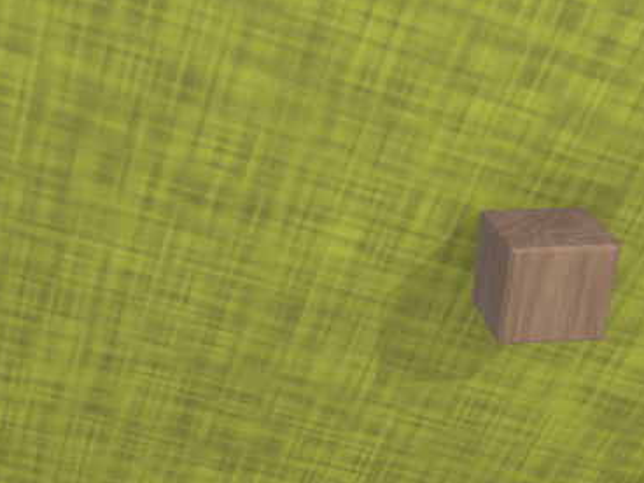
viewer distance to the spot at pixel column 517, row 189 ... 30.1 cm
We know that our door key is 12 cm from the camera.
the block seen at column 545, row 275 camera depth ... 27.6 cm
